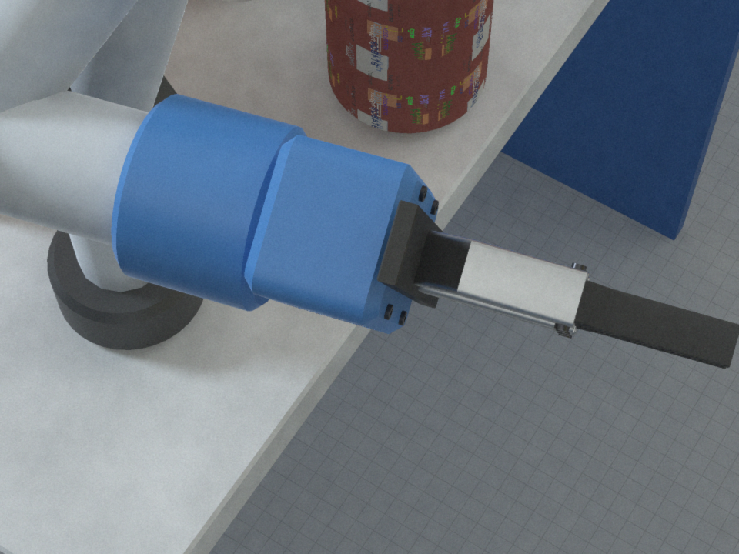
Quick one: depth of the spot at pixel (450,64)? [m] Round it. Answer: 0.81
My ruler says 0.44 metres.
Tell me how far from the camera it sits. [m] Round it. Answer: 0.44
